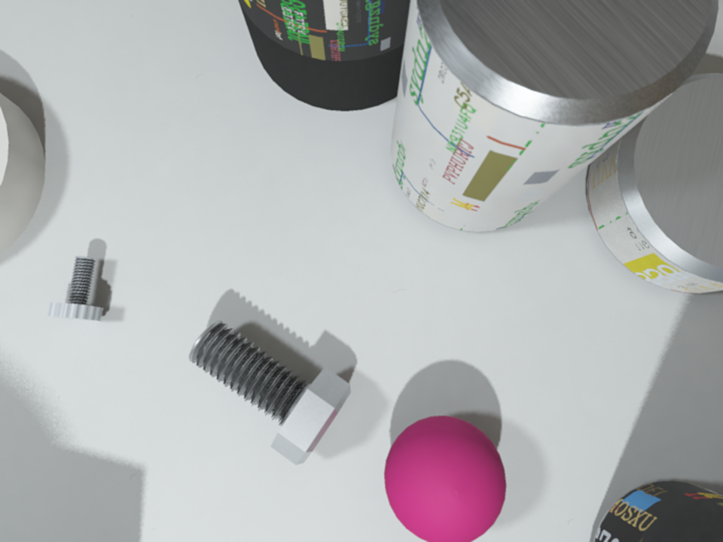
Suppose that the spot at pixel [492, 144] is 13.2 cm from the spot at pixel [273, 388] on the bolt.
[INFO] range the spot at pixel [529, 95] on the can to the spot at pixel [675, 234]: 12.2 cm.
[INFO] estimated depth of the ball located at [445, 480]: 18.5 cm.
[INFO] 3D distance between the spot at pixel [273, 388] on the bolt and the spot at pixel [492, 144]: 13.2 cm.
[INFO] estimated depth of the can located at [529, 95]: 13 cm.
